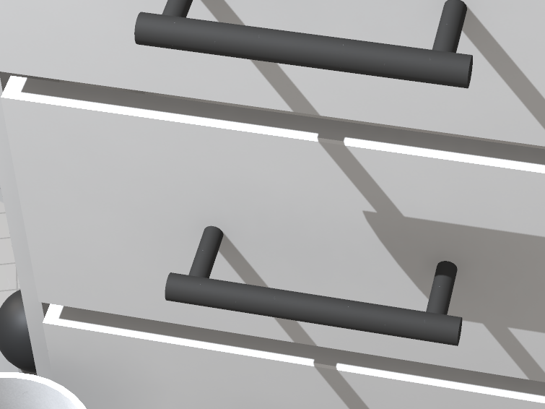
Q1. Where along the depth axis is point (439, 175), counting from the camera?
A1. 0.757 metres

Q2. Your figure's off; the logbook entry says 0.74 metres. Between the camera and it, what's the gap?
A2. 0.74 metres

